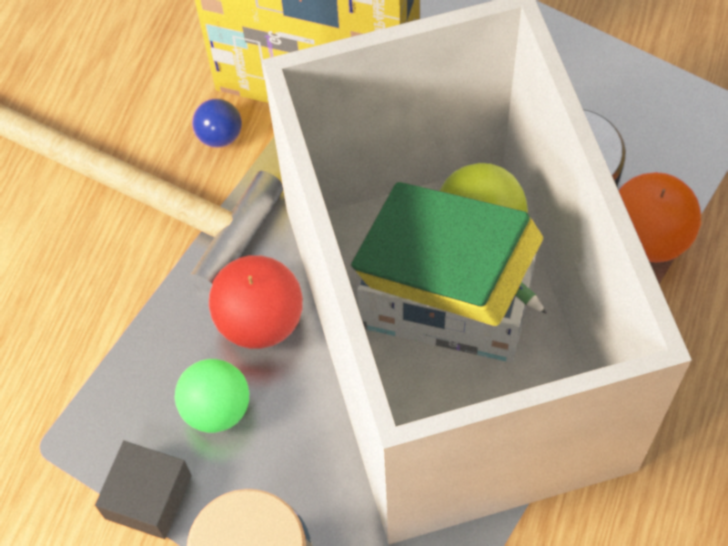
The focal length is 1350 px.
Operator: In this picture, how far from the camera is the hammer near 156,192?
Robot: About 1.131m.
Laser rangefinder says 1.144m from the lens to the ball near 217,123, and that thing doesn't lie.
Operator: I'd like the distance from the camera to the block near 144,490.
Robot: That's 1.002m.
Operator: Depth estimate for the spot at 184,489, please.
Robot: The camera is 1.034m from the spot at 184,489.
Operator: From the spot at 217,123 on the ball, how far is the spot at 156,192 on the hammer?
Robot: 0.078m
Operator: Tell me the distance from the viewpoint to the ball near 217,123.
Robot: You said it's 1.144m.
